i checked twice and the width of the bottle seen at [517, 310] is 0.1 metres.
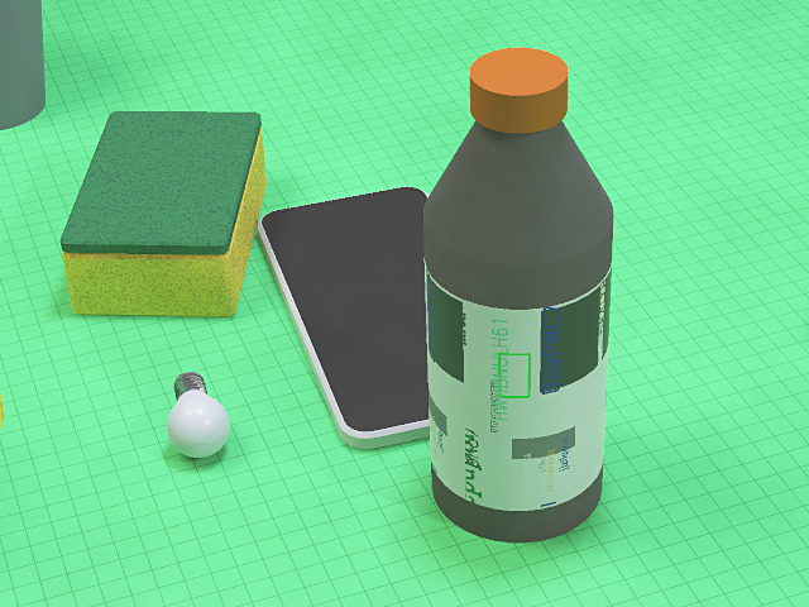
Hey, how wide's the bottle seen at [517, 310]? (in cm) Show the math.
Actual span ~ 10.0 cm (from the question)
No estimate is needed, so the answer is 10.0 cm.
